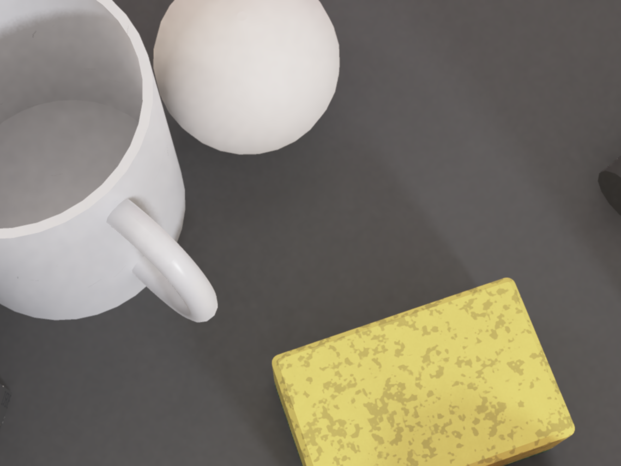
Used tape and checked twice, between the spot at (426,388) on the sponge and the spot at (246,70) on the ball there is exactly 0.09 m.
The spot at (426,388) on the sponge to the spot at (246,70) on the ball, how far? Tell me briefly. From what you told me, 0.09 m.
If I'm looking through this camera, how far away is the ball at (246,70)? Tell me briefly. 0.29 m.
